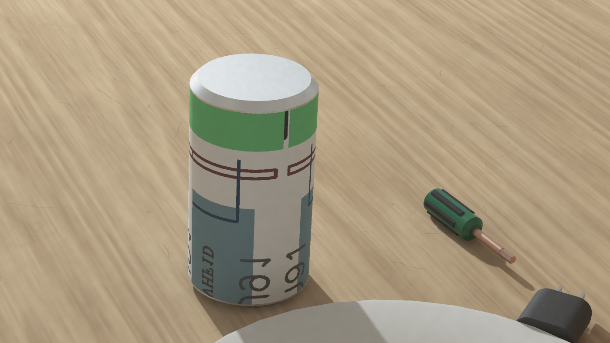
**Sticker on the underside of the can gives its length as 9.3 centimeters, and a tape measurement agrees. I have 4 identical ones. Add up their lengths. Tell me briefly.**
It works out to 37.2 centimeters.

